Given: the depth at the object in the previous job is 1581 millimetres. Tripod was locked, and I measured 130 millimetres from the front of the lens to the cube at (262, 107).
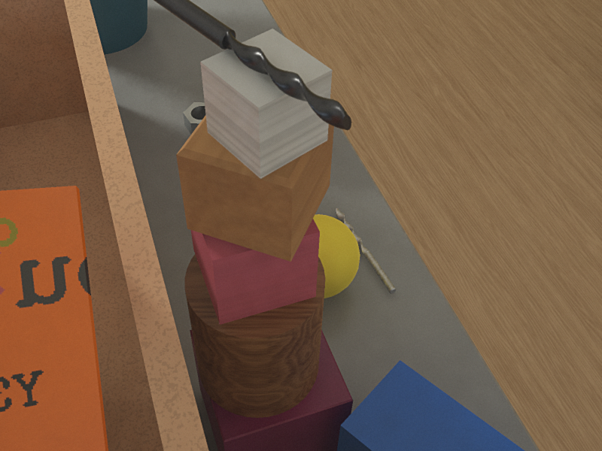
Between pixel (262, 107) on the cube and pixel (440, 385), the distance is 172 millimetres.
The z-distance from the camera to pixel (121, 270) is 298 millimetres.
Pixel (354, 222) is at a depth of 322 millimetres.
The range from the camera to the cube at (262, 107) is 130 millimetres.
